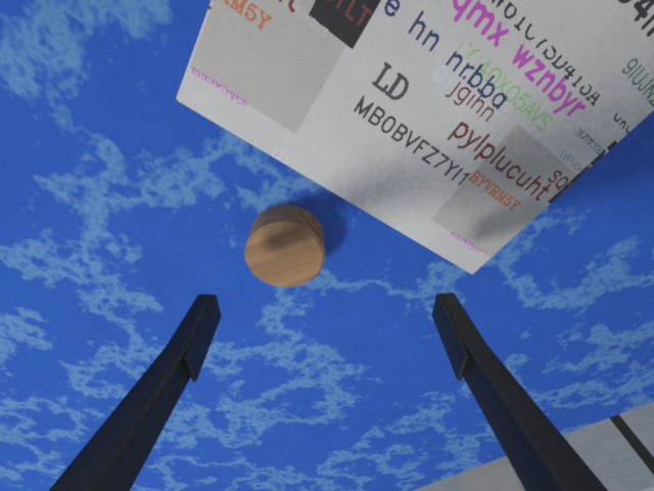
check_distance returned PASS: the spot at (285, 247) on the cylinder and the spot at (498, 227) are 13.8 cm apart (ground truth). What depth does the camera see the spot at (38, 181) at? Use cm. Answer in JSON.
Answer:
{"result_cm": 20}
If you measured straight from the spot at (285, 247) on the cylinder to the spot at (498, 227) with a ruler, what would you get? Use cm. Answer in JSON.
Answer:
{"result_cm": 13.8}
